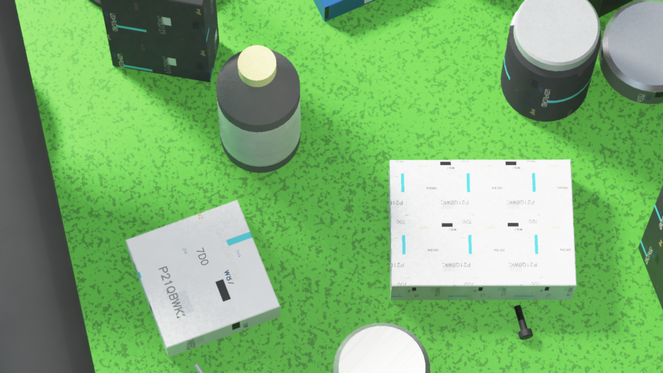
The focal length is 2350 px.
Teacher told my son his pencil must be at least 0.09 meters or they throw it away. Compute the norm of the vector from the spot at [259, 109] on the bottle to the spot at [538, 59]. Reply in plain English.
0.23 meters or so.
